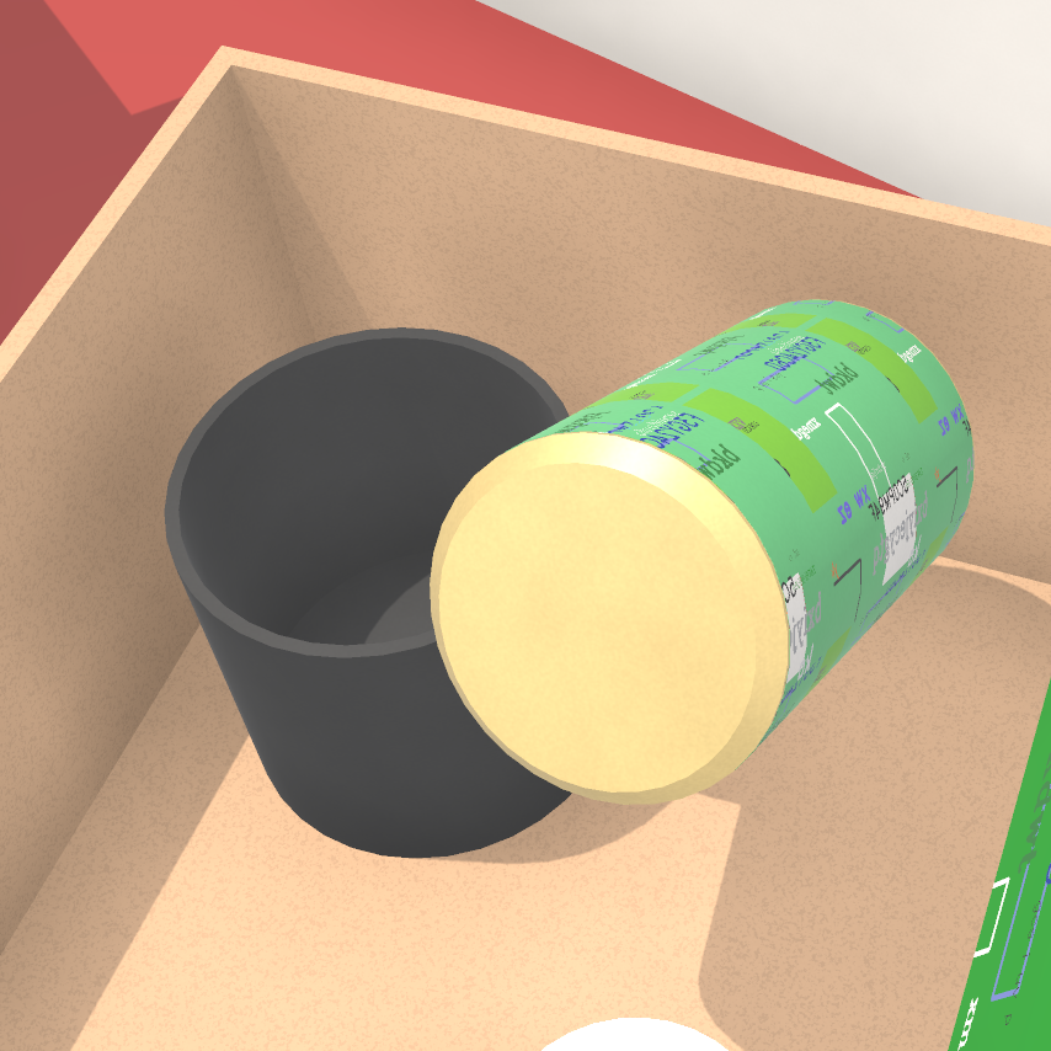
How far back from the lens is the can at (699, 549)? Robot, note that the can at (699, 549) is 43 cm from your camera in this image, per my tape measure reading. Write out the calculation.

Depth ≈ 43.0 cm (from the question)
So the depth is 43.0 cm.
